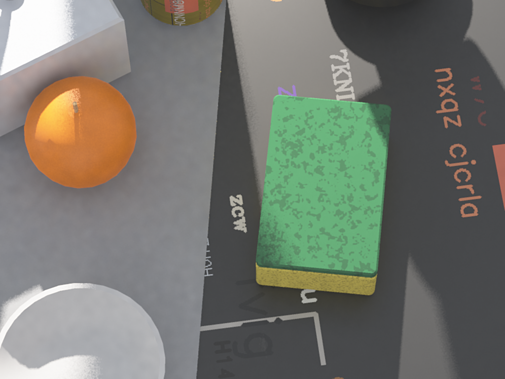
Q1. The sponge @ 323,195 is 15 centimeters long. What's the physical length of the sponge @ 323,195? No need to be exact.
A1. 15 centimeters

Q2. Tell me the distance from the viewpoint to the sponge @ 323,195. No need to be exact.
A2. 162 centimeters

